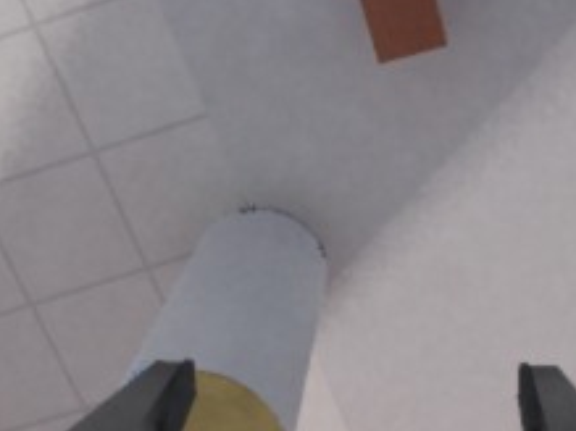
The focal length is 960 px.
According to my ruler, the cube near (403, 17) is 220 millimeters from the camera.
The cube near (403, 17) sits 220 millimeters from the camera.
